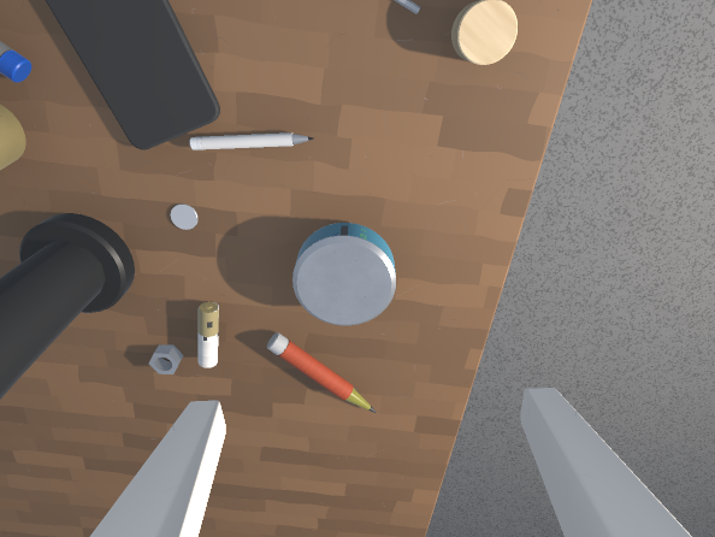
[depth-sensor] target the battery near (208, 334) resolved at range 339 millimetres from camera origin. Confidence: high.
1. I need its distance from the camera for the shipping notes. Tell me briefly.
It's 339 millimetres.
